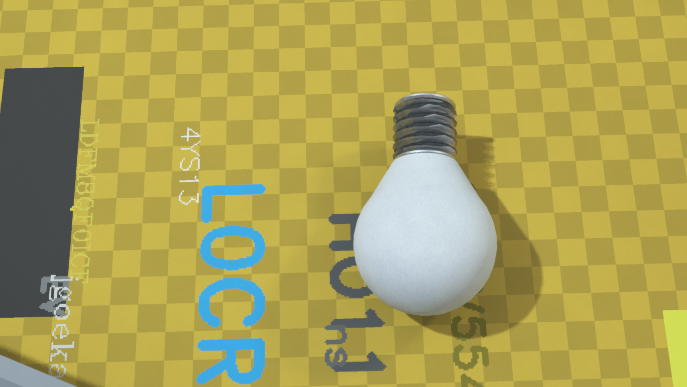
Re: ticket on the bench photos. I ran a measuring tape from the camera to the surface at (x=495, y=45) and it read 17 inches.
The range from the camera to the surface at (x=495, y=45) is 17 inches.
